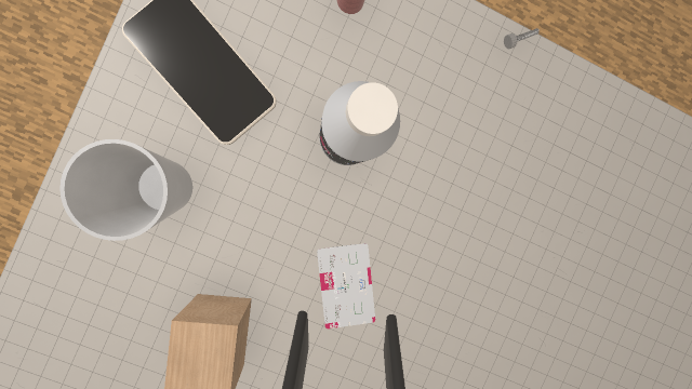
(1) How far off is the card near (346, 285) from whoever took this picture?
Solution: 37 cm.
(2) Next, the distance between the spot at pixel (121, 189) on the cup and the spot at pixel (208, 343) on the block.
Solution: About 15.8 cm.
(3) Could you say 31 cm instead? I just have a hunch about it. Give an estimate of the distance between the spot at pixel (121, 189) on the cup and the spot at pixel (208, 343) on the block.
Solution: It comes to 15.8 cm.
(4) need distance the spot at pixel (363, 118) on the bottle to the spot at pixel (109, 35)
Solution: My estimate is 29.1 cm.
